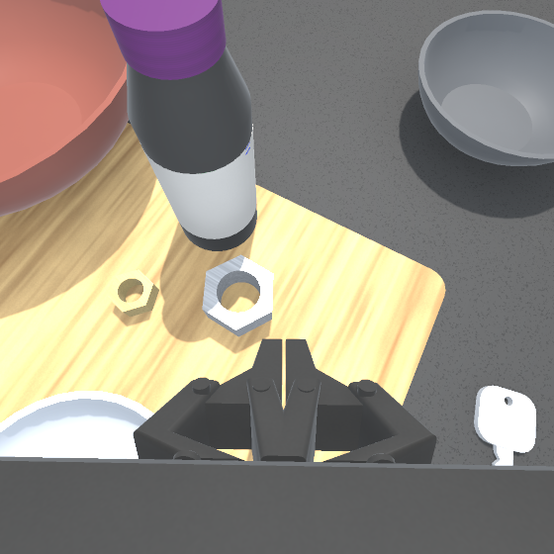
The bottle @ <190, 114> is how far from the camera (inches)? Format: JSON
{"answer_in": 4}

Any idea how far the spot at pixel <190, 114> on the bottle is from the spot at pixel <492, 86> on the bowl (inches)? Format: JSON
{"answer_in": 8.8}

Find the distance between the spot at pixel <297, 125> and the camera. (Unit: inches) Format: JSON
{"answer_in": 8.5}

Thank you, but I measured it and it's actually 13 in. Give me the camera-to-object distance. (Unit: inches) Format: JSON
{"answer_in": 13}

